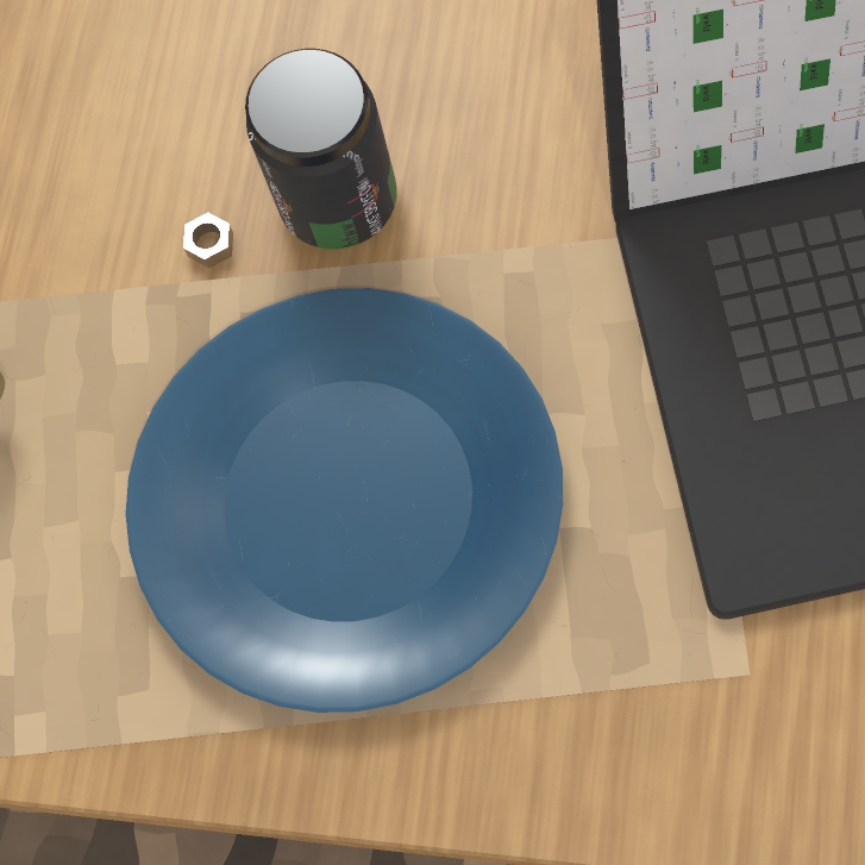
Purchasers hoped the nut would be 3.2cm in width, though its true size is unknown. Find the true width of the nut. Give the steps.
Distance from the camera ≈ 110.0 cm
Edges: (185, 251), (231, 229)
Apparent size = √((231 − 185)² + (251 − 229)²) = 51 px
Focal length ≈ 1910 px
True size = distance from the camera × apparent size ÷ focal length = 110.0 × 51 ÷ 1910 = 2.9 cm
